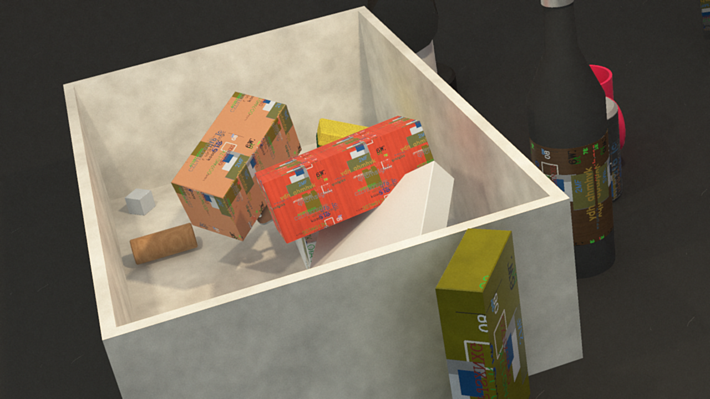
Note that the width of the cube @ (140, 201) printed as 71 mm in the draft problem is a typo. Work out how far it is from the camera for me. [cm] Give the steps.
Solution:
Real size ≈ 3.4 cm
Edge pixels: (127, 205), (153, 198)
Size in pixels = √((153 − 127)² + (205 − 198)²) = 27 px
Focal length ≈ 1090 px
Depth = focal length × real size / size in pixels = 1090 × 3.4 / 27 = 137.3 cm
